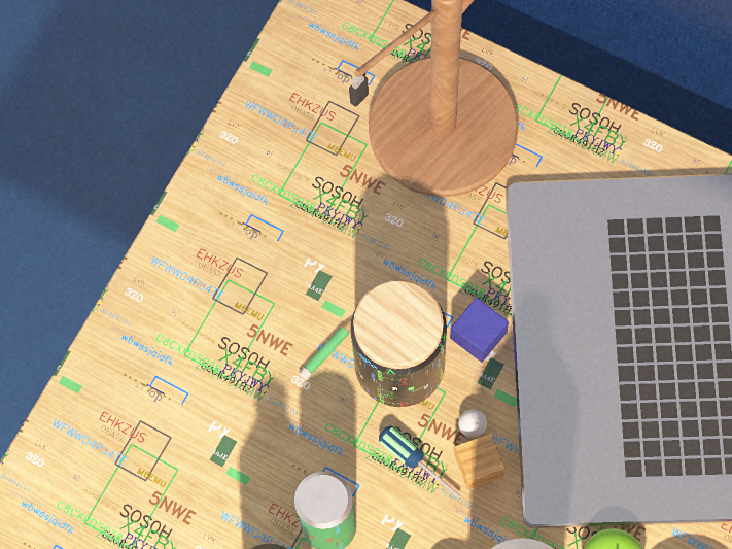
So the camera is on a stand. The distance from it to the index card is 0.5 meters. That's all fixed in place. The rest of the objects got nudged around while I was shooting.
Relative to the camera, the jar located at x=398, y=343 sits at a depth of 1.77 meters.
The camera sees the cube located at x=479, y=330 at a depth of 1.88 meters.
